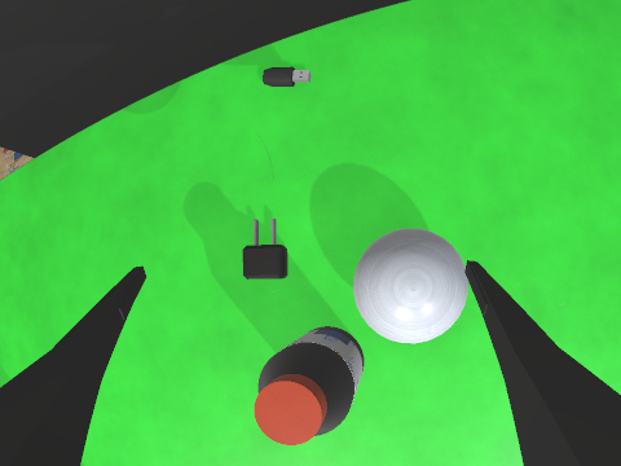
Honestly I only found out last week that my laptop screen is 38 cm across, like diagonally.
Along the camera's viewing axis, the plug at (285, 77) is 28 cm out.
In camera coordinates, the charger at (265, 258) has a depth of 27 cm.
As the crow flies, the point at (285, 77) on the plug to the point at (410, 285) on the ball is 18 cm.
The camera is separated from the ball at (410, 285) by 20 cm.
